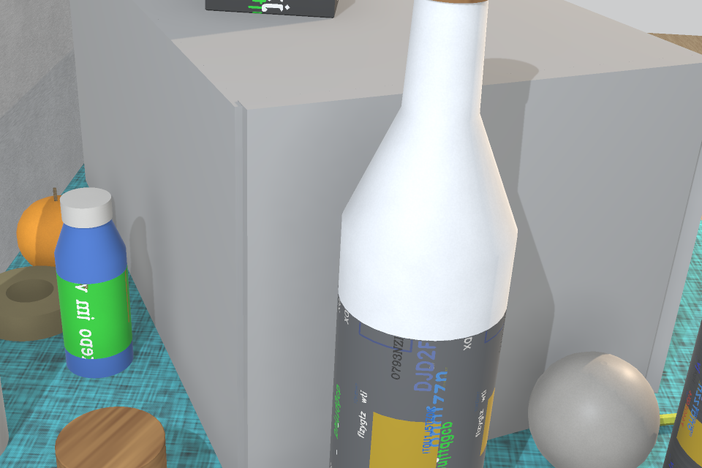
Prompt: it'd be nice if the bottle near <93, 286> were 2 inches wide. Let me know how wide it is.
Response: 1.7 inches

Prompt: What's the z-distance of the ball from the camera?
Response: 19.5 inches

